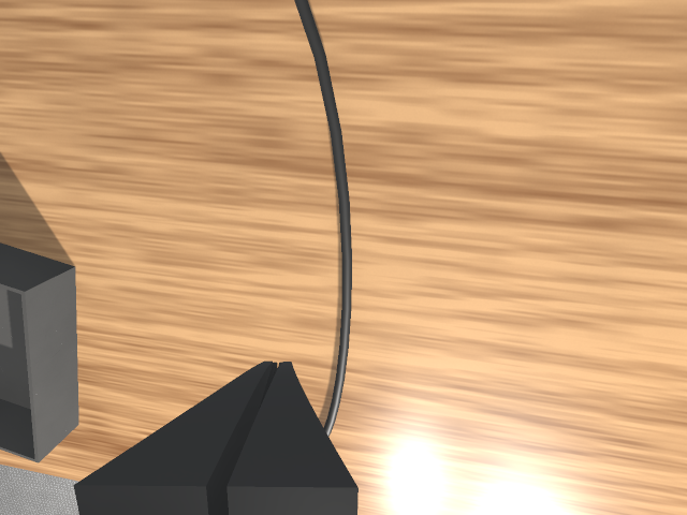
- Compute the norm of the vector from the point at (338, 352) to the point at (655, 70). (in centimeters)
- Straight line: 19.5 centimeters.
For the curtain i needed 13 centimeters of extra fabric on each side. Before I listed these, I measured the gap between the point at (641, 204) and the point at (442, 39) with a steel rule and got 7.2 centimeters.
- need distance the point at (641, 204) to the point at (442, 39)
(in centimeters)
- Straight line: 7.2 centimeters.
